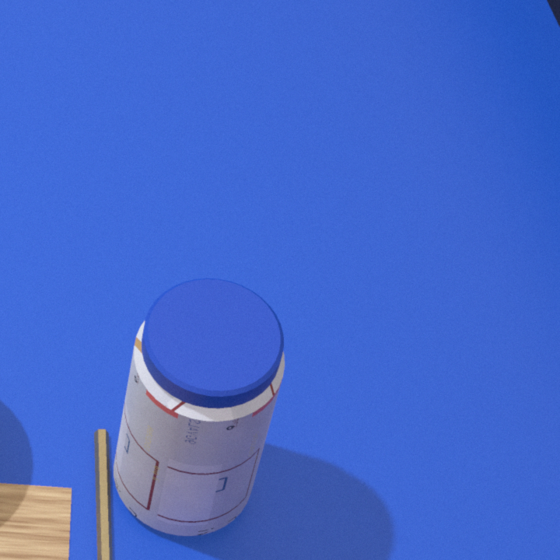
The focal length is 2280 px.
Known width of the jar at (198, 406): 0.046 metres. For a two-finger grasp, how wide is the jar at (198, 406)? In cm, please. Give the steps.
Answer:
Real span = 4.6 cm (from the question)
So the width is 4.6 cm.
